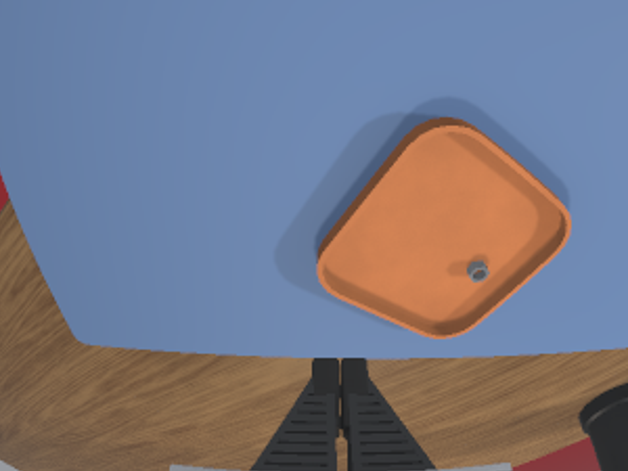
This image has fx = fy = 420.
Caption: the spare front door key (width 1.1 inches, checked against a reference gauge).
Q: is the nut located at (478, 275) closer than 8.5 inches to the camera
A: no
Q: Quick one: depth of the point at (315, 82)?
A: 7.8 inches
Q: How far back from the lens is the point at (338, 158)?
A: 8.8 inches
